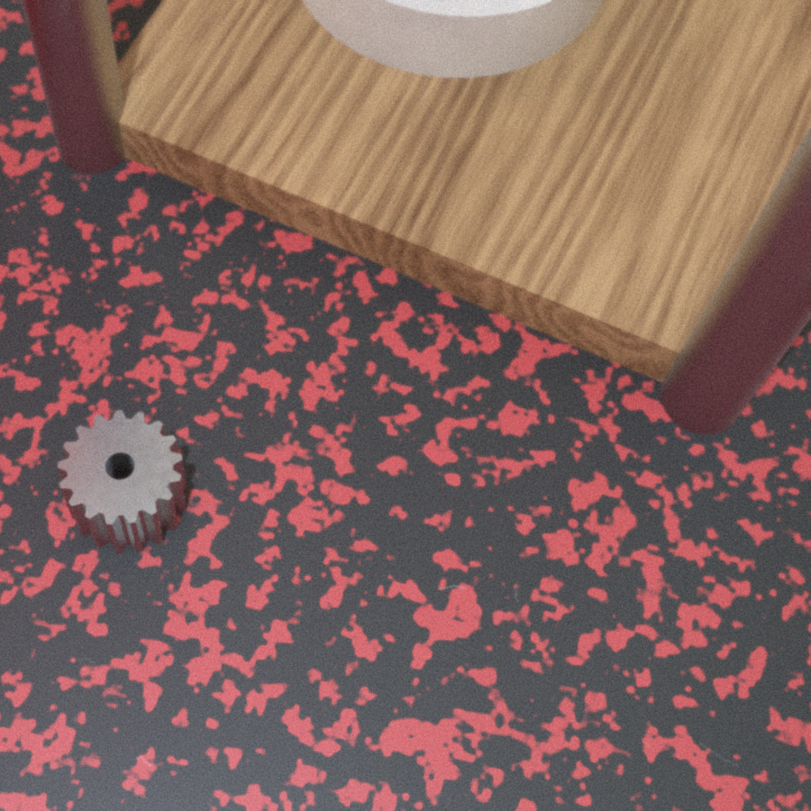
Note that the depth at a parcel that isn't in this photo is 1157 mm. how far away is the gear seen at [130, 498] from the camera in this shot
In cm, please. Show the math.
Actual size ≈ 2.9 cm
Edges: (65, 502), (182, 461)
Size in the image = √((182 - 65)² + (502 - 461)²) = 124 px
Focal length ≈ 1310 px
Distance = focal length · actual size / size in the image = 1310 · 2.9 / 124 = 30.6 cm
